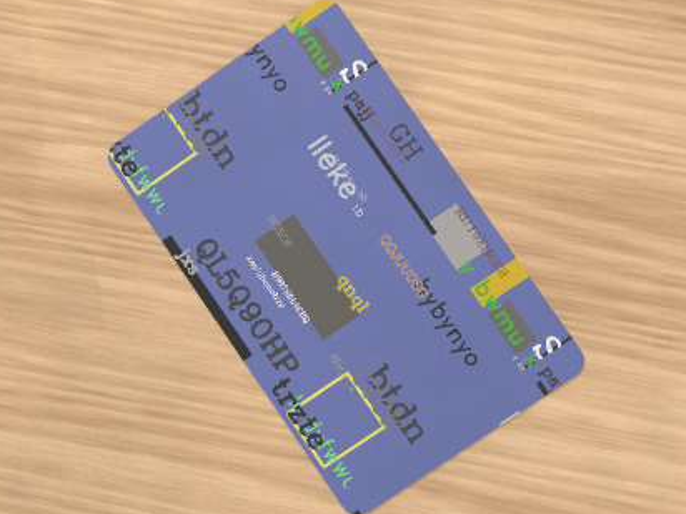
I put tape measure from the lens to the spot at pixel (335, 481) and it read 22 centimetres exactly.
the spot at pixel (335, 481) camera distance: 22 centimetres
